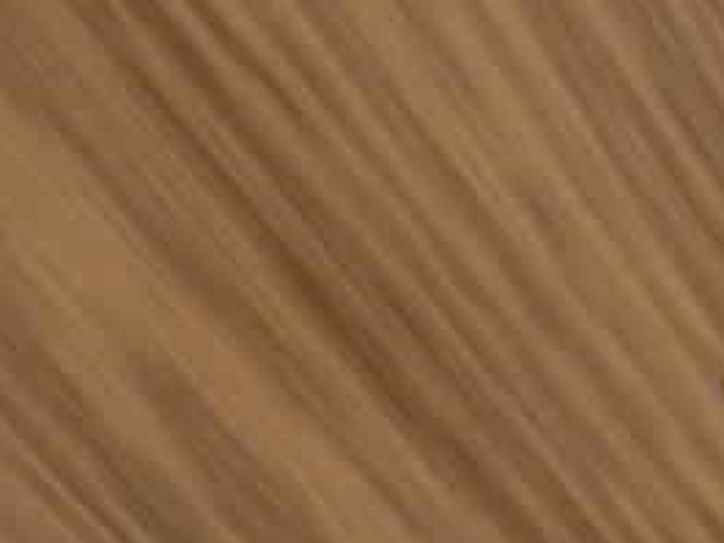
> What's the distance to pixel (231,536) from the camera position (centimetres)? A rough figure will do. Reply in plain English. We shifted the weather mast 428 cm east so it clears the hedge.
I'd estimate 23 cm.
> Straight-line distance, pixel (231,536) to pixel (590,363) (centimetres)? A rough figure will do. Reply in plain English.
Estimated: 7 cm.
